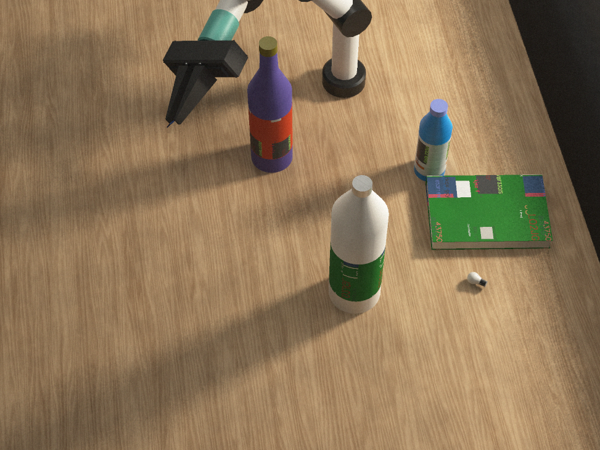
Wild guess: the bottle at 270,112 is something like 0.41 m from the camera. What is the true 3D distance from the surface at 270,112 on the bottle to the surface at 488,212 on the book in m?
It comes to 0.42 m.
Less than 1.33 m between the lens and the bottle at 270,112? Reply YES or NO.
NO
